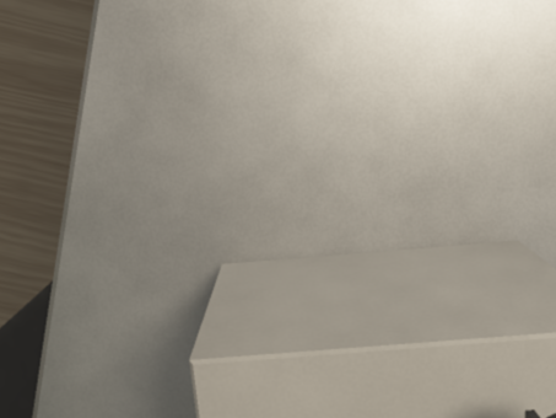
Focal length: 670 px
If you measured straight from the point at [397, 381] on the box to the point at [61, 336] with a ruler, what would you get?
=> about 4.9 inches
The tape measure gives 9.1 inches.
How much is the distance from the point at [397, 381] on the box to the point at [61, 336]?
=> 9.1 inches
